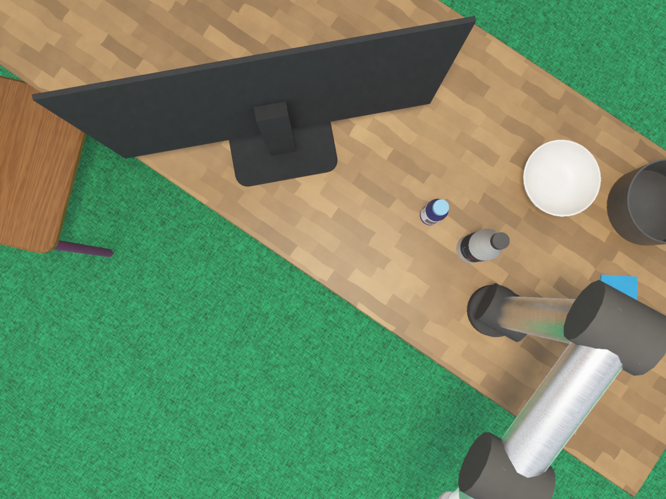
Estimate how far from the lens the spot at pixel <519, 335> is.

1.155 m or so.

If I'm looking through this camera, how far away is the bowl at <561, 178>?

Close to 1.303 m.

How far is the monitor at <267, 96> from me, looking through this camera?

Approximately 0.988 m.

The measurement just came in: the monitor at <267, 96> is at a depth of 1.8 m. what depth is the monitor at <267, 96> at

According to the information above, 1.8 m.

